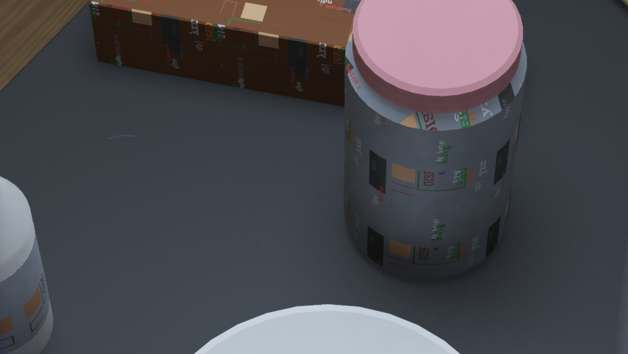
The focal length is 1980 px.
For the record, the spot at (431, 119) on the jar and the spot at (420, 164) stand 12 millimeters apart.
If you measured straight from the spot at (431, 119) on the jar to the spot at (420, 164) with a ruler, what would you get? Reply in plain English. That's given as 12 millimeters.
